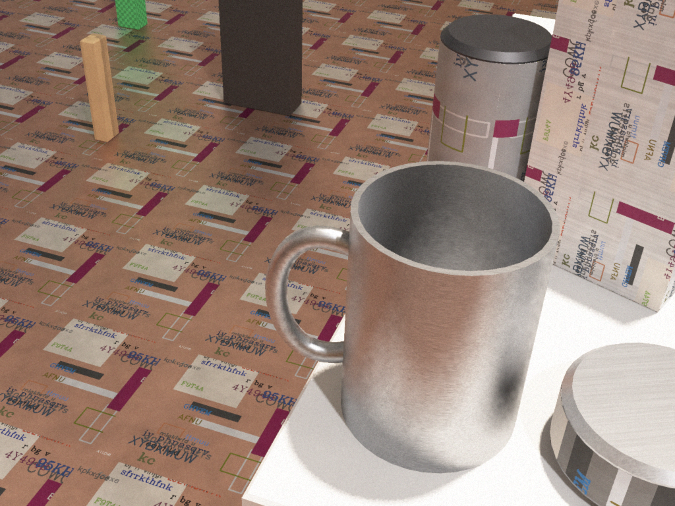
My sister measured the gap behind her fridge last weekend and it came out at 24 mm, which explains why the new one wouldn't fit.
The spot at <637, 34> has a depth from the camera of 401 mm.
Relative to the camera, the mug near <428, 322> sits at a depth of 317 mm.
